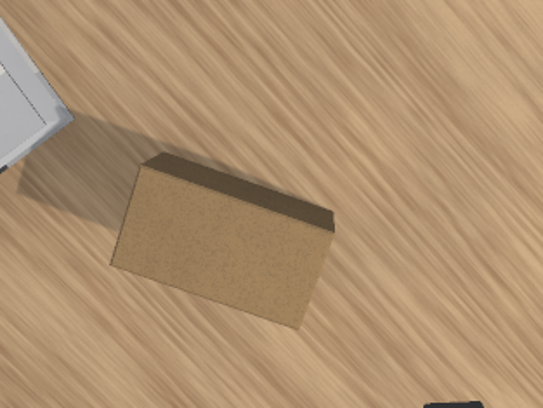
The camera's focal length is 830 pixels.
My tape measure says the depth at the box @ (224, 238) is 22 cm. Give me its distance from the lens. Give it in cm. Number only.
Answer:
22
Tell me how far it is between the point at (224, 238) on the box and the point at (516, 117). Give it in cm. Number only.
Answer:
9.5
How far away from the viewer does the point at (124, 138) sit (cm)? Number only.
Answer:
25.3
